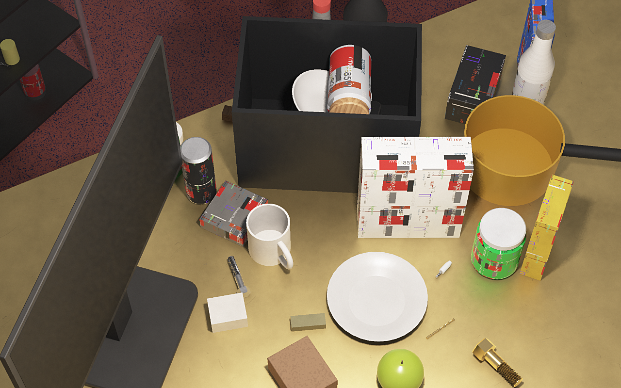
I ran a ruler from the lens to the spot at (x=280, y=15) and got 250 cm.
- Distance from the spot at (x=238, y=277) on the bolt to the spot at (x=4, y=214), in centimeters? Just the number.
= 31
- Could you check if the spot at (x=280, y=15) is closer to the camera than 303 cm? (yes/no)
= yes
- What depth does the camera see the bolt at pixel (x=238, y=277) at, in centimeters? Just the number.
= 142
